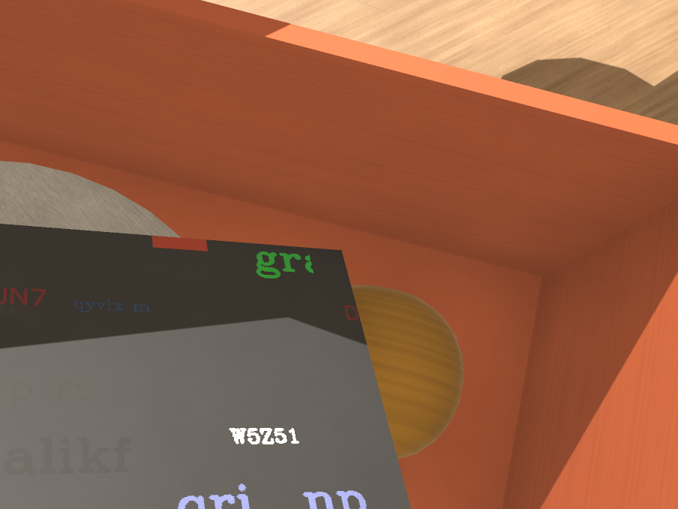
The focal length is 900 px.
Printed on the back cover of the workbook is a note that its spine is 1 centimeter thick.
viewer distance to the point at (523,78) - 44 centimeters
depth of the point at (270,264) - 32 centimeters
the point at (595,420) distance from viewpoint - 31 centimeters
